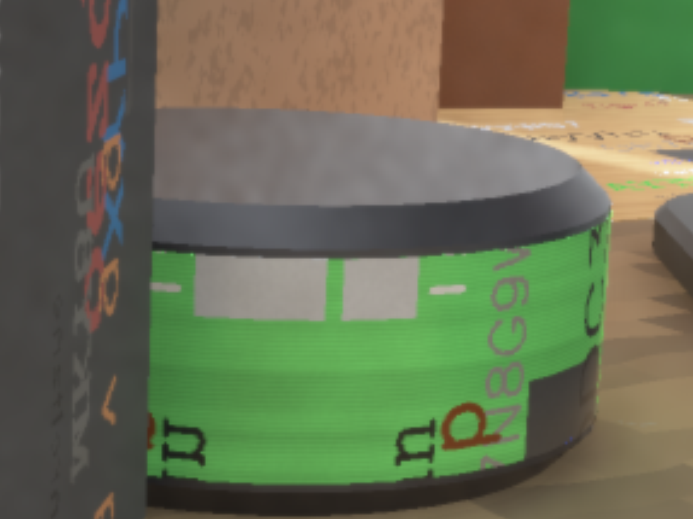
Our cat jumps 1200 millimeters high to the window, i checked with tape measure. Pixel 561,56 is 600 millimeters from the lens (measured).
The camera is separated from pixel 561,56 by 600 millimeters.
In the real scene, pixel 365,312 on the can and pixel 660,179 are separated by 258 millimeters, point to point.
